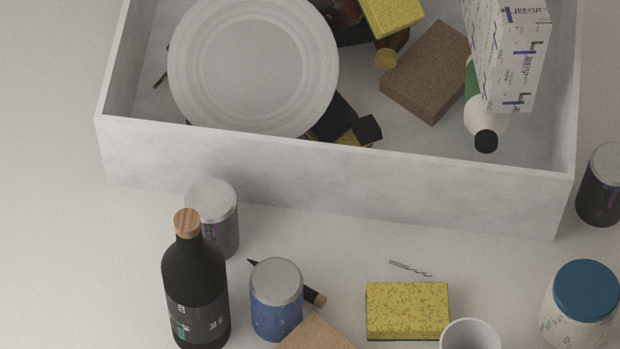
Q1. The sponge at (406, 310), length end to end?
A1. Around 0.1 meters.

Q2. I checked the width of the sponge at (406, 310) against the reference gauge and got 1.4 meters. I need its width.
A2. Roughly 0.07 meters. The 1.4 meters figure must have the wrong number or unit.

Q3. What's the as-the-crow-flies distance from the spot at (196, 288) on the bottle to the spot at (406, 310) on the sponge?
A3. Around 0.3 meters.

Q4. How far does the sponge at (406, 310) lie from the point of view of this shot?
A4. Around 1.81 meters.

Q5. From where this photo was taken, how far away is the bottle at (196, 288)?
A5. Around 1.66 meters.

